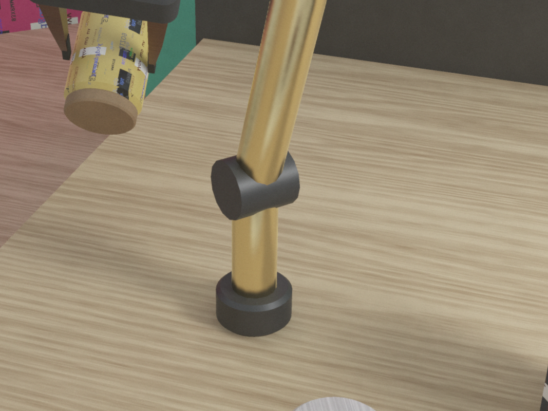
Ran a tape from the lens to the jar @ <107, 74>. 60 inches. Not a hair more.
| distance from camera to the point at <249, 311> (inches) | 52 |
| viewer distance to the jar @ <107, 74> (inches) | 60 |
